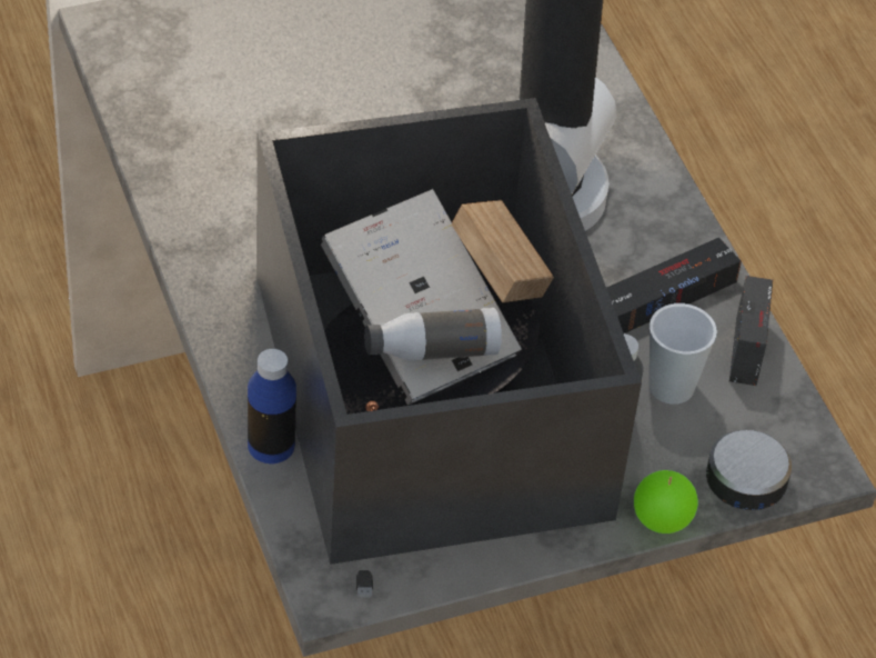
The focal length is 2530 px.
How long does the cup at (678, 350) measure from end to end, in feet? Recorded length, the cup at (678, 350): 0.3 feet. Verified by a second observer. The answer is 0.3 feet.
